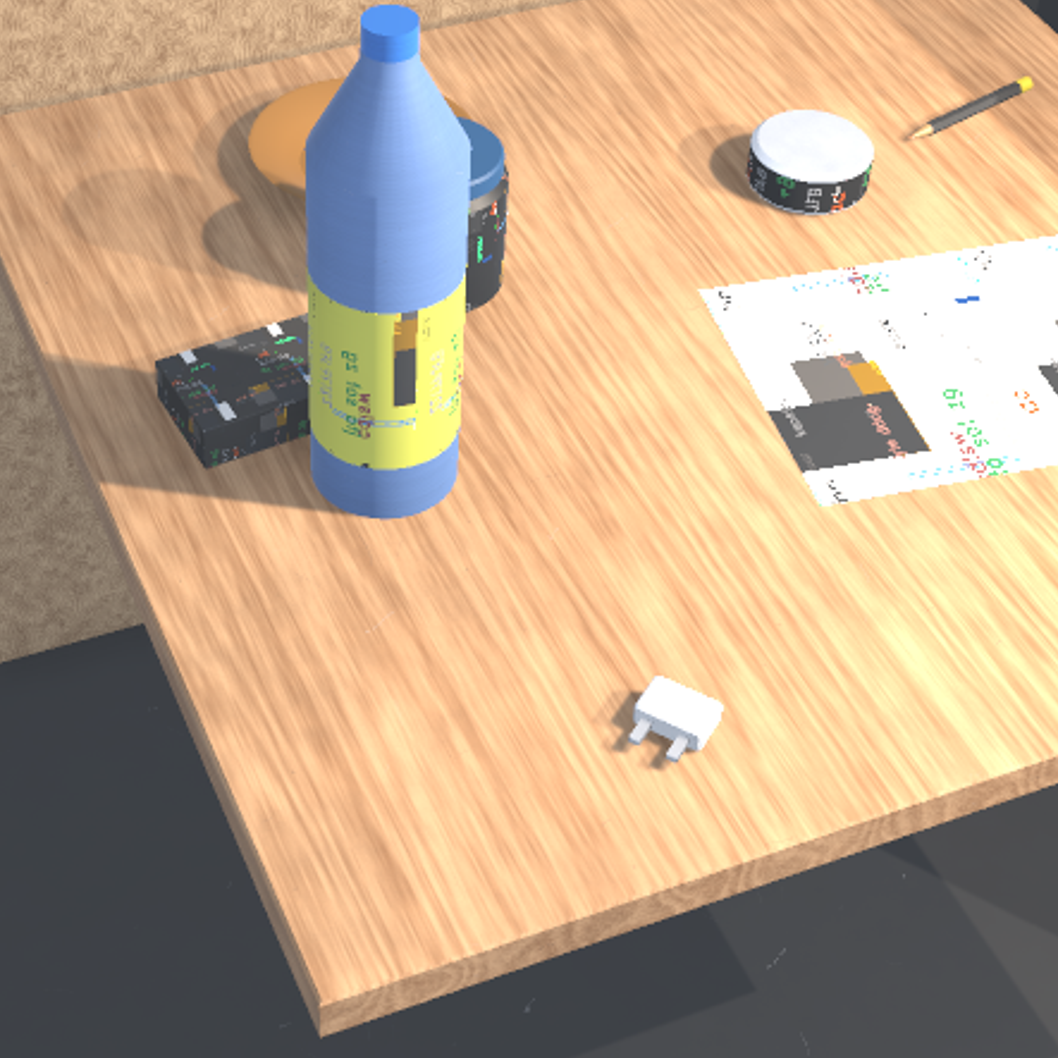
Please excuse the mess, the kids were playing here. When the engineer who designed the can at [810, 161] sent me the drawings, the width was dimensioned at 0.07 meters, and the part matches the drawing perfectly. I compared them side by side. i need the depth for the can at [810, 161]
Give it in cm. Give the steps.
Real span = 7.0 cm (as stated)
Opposite edges: (748, 162), (870, 162)
Apparent span = 870 - 748 = 122 px
Focal length: about 2220 px
Distance from the camera = focal length * real span / apparent span = 2220 * 7.0 / 122 = 127.4 cm
